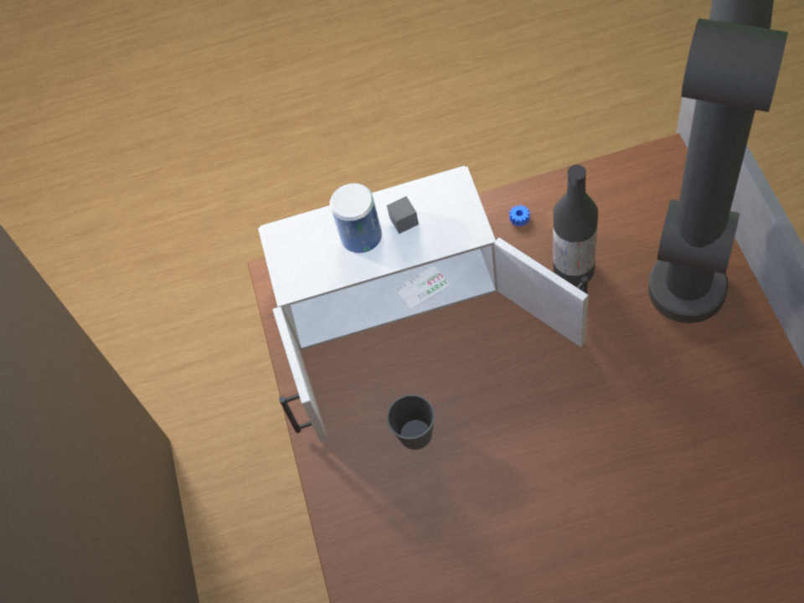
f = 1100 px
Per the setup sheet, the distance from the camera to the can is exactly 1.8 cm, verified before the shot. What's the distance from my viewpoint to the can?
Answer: 1.8 cm can't be right. It looks like about 1.8 metres.
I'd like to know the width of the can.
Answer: 0.07 metres
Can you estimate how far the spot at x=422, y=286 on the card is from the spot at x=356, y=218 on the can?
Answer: 0.28 metres
